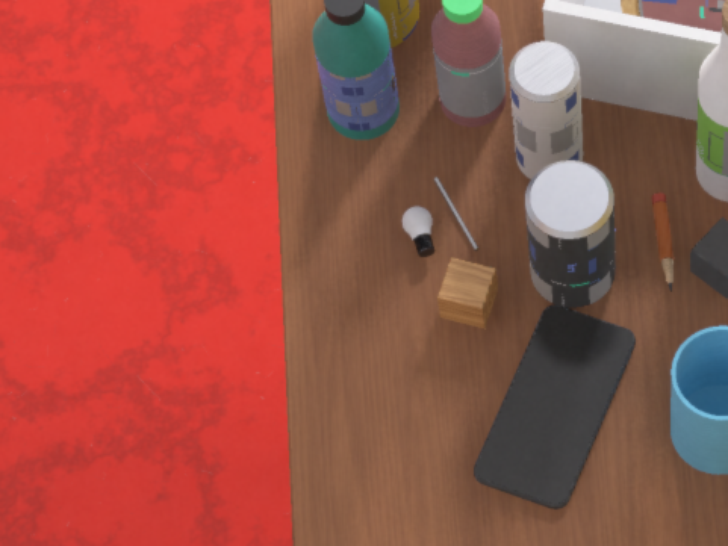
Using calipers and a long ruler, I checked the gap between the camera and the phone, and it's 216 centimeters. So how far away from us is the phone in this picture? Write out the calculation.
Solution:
Depth = 216.0 cm (given)
No estimate is needed, so the answer is 216.0 cm.
